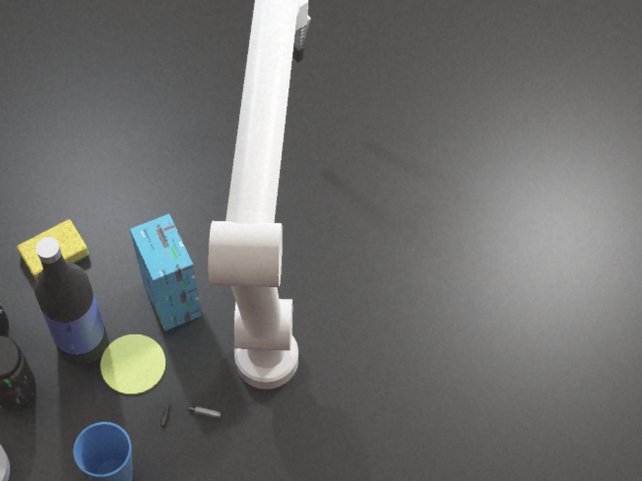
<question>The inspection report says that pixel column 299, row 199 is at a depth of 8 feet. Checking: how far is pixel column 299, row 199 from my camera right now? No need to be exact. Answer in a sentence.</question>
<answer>The distance between the lens and pixel column 299, row 199 is 8 feet.</answer>
